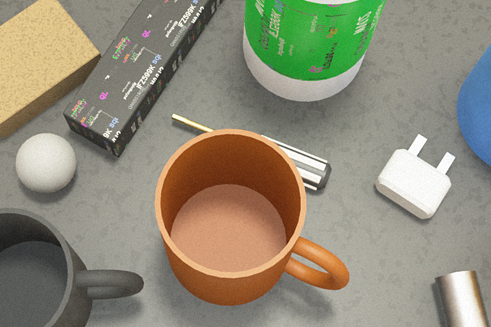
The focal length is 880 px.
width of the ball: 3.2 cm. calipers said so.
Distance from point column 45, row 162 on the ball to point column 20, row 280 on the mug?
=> I get 6.5 cm.
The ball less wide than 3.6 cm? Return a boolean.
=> true
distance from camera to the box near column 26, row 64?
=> That's 50 cm.
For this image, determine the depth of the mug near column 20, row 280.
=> Depth: 47.3 cm.
